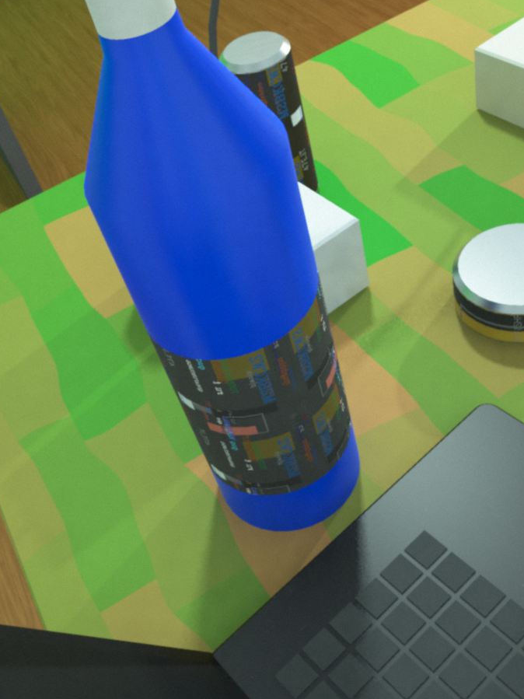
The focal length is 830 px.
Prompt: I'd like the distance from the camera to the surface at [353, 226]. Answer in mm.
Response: 558 millimeters

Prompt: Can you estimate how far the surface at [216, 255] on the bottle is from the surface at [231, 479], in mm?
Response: 168 millimeters

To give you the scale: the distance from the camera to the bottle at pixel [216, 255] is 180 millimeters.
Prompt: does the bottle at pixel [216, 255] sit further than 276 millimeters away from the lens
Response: No

